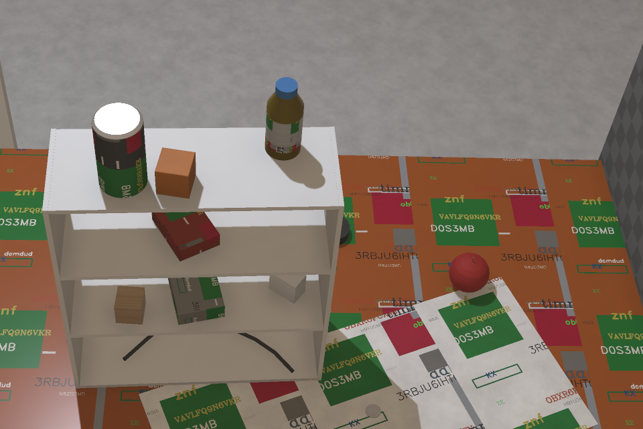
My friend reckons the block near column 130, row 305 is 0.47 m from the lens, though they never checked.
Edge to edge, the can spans 0.06 m.
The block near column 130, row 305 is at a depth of 1.67 m.
